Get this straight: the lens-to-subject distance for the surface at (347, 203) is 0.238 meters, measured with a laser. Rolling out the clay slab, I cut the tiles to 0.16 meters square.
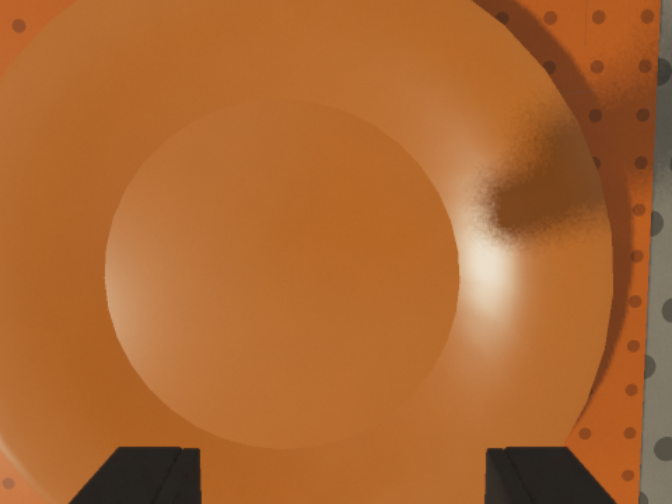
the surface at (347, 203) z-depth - 0.238 meters
